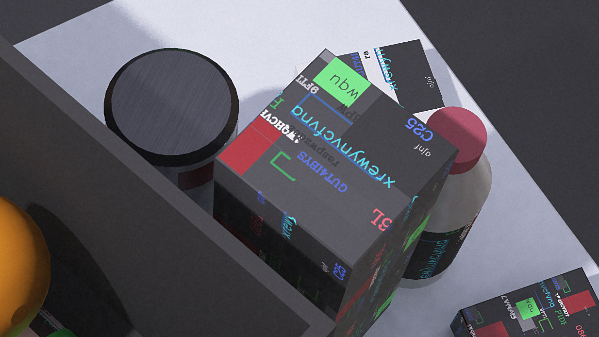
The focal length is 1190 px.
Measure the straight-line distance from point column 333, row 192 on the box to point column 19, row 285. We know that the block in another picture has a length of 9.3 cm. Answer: 15.8 cm
